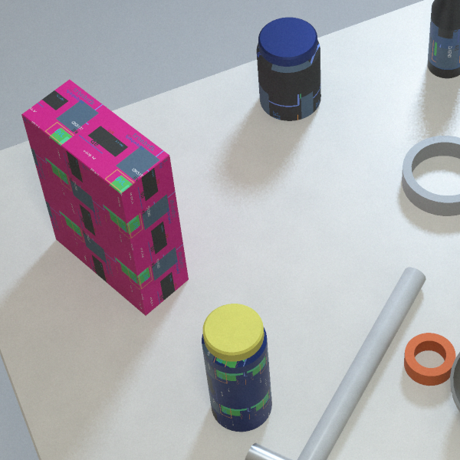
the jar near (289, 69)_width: 0.07 m.
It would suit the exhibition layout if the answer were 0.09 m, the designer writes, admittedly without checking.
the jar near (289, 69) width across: 0.07 m.
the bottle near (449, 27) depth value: 1.56 m.
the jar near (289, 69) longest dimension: 0.12 m.
